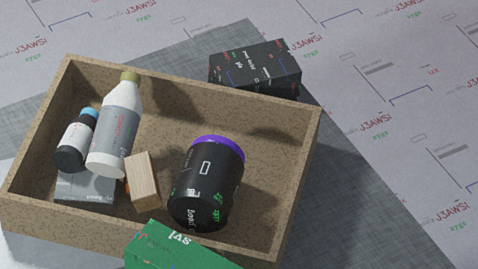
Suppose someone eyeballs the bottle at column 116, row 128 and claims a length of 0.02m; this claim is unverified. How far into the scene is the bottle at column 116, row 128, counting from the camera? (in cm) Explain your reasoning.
Actual size: about 15.7 cm
Endpoints: (103, 175), (132, 73)
Size in pixels = sqrt((132 - 103)^2 + (175 - 73)^2) = 106 px
Focal length: about 1280 px
Distance = focal length * actual size / size in pixels = 1280 * 15.7 / 106 = 189.6 cm
